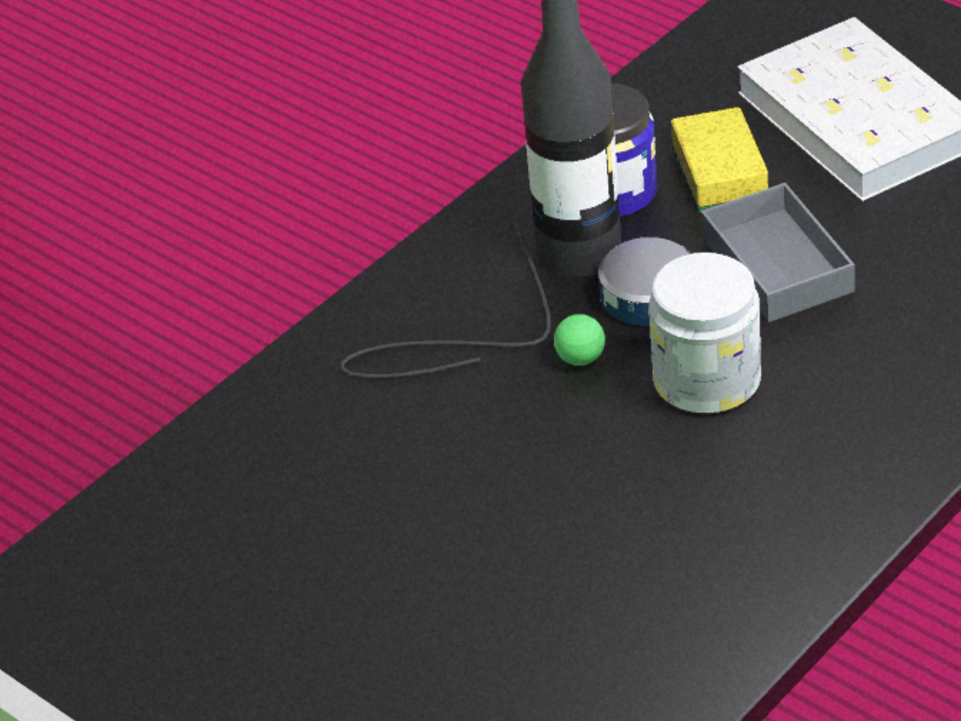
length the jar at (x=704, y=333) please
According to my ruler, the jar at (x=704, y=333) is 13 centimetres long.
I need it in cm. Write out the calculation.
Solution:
Actual span ≈ 13.0 cm (from the question)
Answer: 13.0 cm
